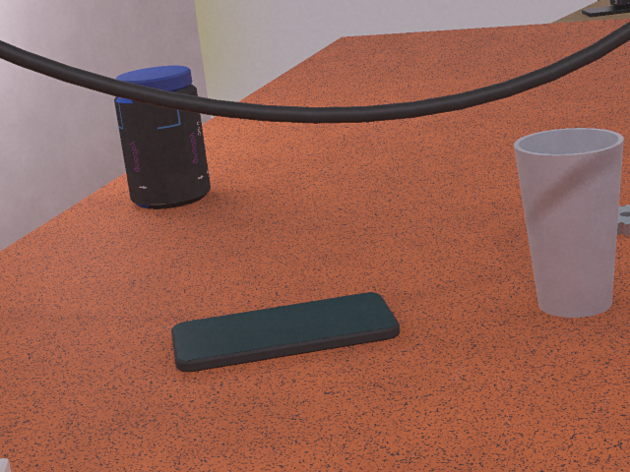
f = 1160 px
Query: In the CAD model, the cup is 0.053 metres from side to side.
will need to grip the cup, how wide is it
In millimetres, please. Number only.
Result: 53
